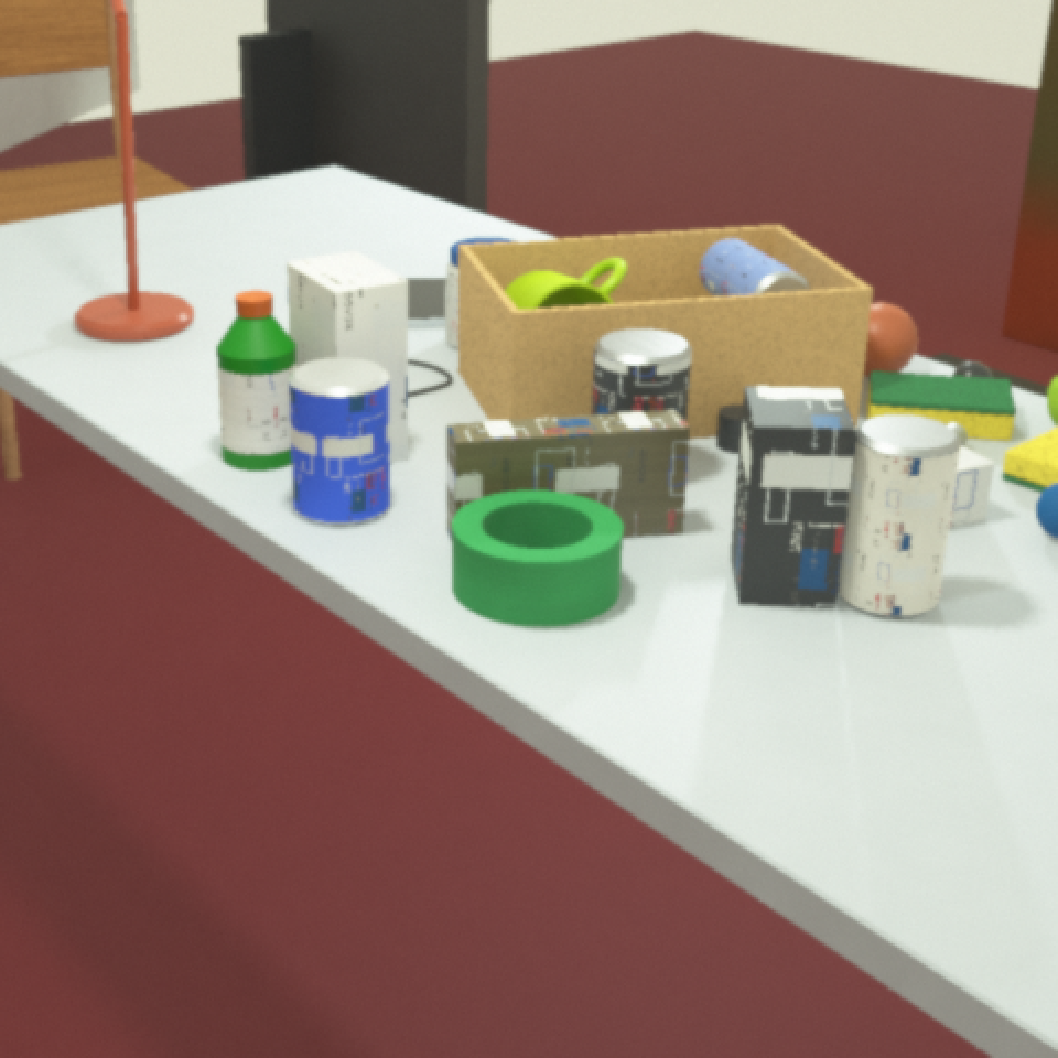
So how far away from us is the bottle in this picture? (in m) 1.35 metres.
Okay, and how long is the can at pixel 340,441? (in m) 0.12 metres.
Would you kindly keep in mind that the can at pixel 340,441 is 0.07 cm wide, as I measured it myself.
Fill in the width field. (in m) That 0.07 cm doesn't fit this picture. I'd estimate 0.07 metres.
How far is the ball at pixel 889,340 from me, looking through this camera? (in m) 1.51 metres.
